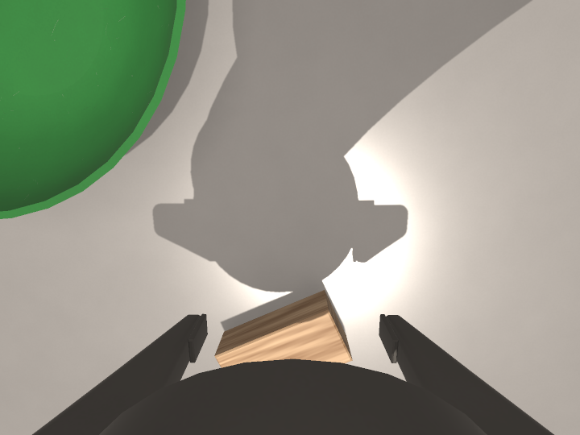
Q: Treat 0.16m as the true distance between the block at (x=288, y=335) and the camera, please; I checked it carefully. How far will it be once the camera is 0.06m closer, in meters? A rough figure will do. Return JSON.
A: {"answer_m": 0.1}
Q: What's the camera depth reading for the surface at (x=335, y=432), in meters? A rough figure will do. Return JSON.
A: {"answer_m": 0.04}
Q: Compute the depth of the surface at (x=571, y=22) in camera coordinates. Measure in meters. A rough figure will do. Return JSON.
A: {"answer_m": 0.15}
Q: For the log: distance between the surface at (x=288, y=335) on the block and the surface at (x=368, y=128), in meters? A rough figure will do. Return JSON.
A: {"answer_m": 0.11}
